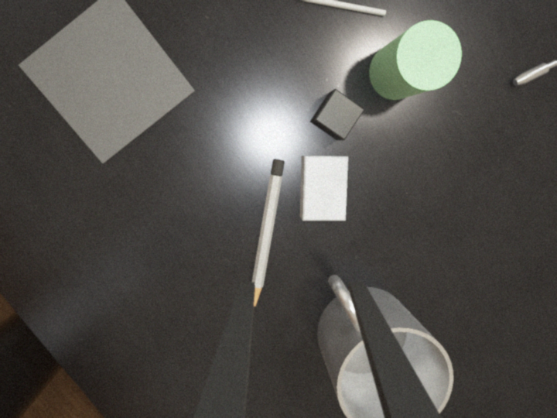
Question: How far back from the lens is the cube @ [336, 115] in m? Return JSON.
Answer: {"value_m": 0.322}

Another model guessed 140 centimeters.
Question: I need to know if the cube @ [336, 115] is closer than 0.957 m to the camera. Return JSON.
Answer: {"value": true}

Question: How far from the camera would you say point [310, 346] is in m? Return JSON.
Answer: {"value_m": 0.384}

